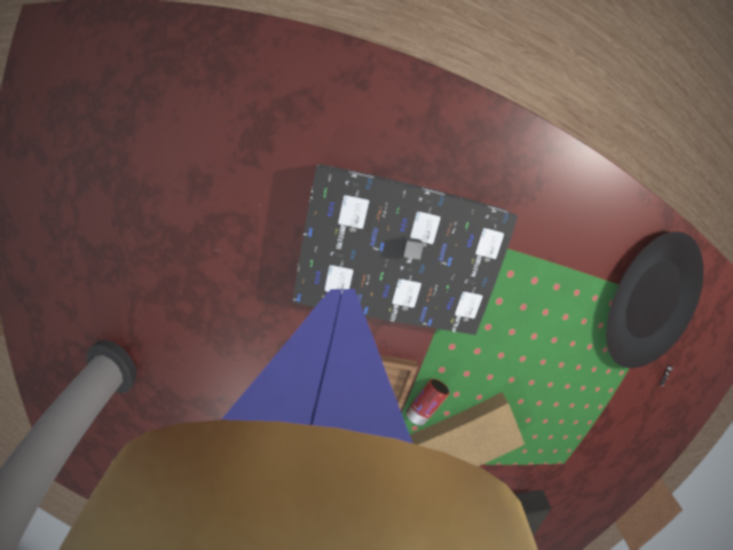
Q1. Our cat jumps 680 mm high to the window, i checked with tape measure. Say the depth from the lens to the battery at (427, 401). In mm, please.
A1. 444 mm

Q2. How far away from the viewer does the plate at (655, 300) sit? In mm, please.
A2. 437 mm

